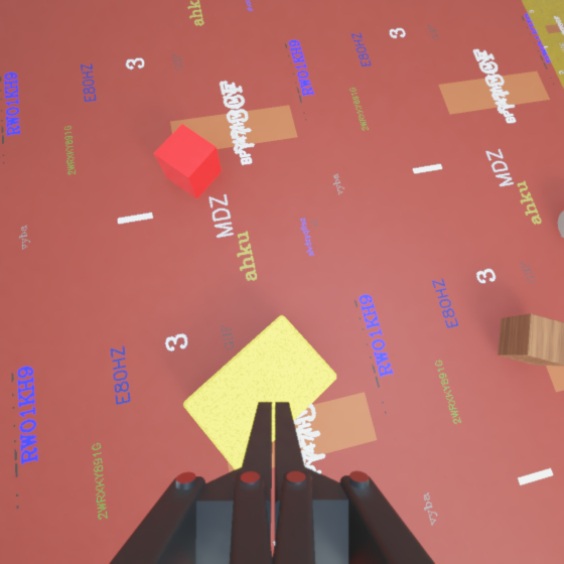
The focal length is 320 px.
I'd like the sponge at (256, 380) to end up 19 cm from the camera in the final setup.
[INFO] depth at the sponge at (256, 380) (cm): 24.7
